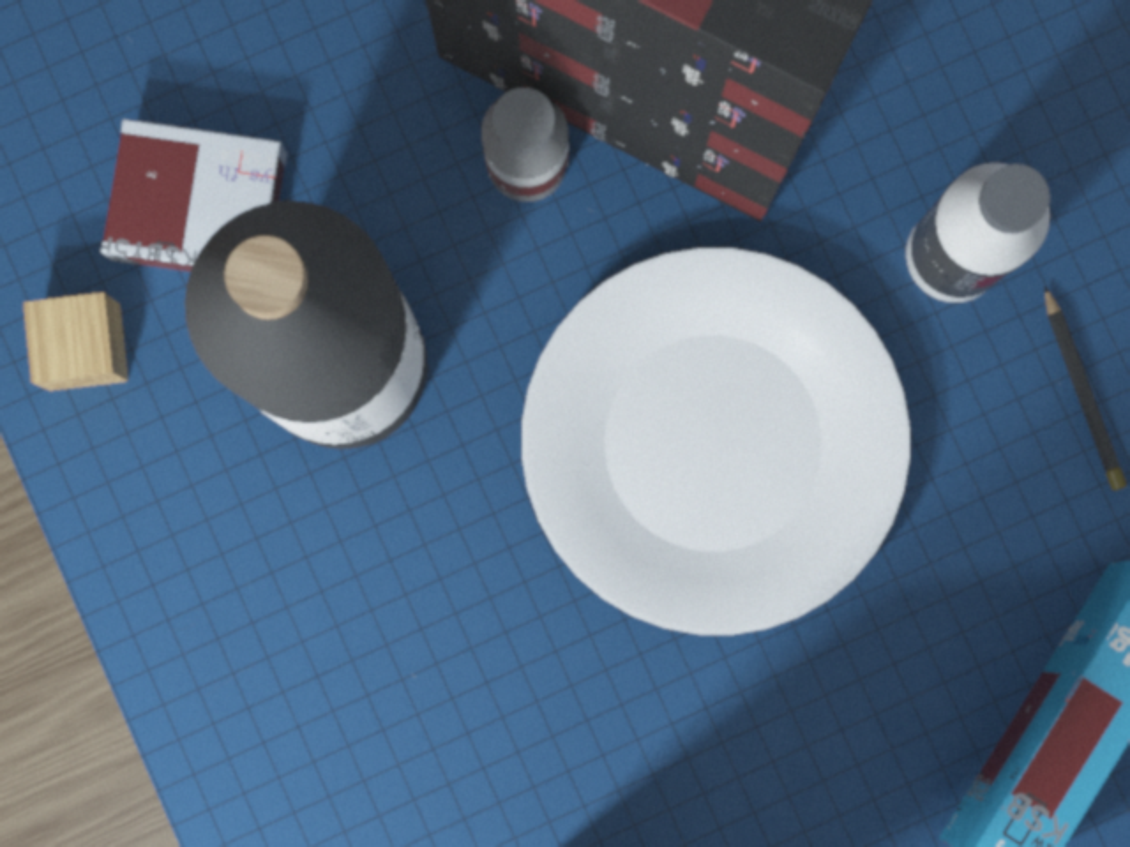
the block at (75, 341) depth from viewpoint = 112 centimeters
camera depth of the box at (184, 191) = 114 centimeters
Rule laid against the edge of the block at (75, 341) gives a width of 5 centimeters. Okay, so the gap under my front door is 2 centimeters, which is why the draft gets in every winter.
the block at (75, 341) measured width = 5 centimeters
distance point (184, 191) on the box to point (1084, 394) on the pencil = 50 centimeters
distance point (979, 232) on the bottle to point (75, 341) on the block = 47 centimeters
